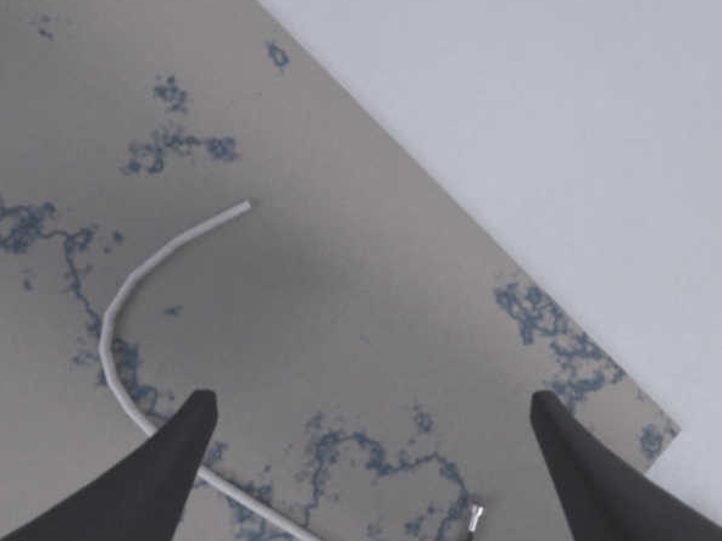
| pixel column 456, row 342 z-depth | 204 millimetres |
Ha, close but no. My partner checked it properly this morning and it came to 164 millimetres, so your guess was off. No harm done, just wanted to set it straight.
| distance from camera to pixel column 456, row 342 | 164 millimetres |
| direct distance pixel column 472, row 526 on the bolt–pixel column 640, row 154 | 123 millimetres |
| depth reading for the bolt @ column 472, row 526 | 156 millimetres |
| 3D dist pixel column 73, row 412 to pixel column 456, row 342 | 106 millimetres |
